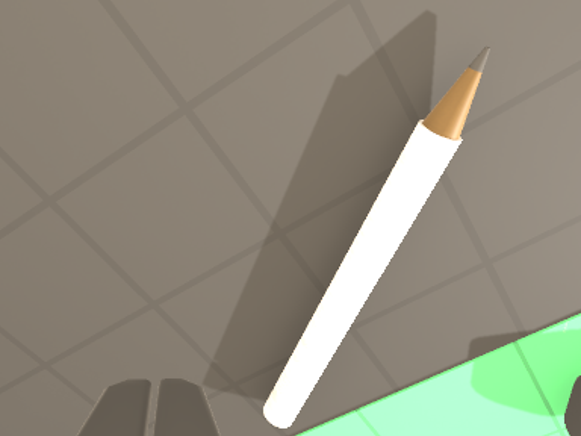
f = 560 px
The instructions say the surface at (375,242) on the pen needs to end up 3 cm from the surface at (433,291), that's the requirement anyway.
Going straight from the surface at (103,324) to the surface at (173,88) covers 8 cm.
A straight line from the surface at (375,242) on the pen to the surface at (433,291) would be 4 cm long.
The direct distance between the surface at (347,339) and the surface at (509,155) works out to 7 cm.
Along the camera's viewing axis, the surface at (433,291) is 17 cm out.
